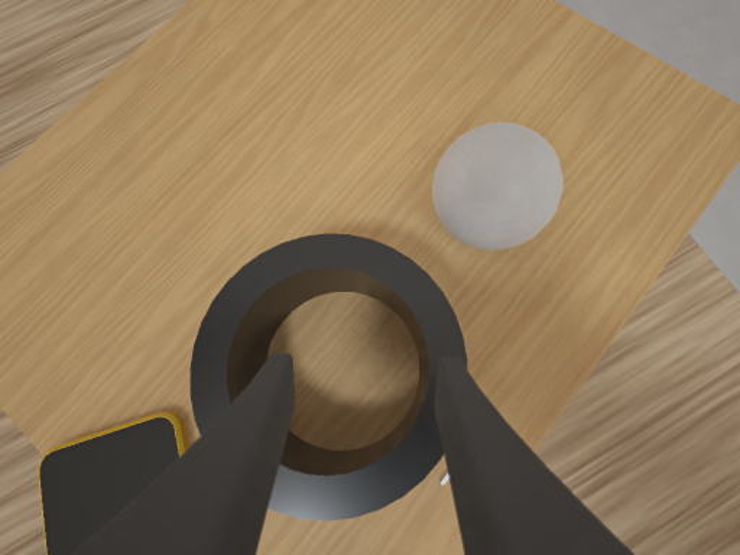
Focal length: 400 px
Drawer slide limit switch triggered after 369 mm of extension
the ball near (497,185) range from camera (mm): 156
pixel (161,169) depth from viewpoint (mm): 226
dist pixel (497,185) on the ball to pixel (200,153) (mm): 167
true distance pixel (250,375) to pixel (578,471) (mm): 154
